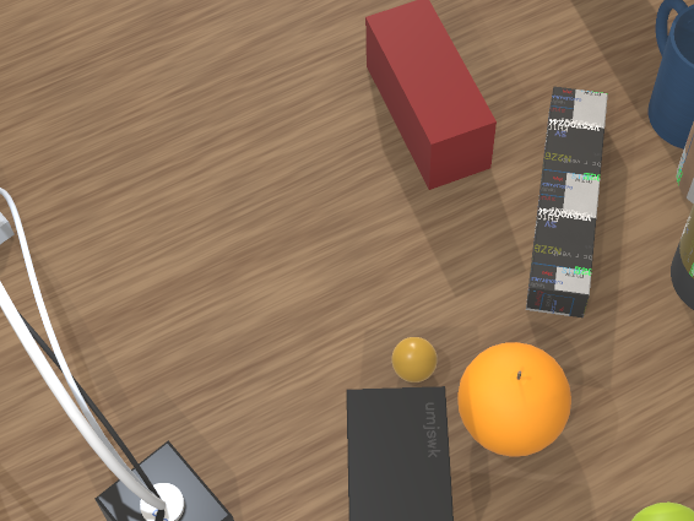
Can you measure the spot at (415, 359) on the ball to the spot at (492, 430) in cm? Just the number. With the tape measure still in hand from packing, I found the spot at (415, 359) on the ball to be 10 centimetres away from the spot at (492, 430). 10
